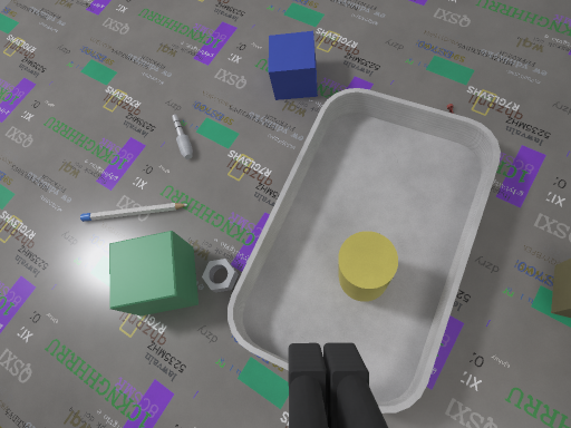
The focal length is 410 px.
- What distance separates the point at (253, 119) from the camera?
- roughly 41.9 cm
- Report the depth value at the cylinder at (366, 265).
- roughly 28.6 cm
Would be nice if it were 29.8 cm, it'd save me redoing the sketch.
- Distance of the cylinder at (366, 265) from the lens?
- roughly 28.6 cm
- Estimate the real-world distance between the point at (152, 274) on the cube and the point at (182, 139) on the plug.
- roughly 15.1 cm
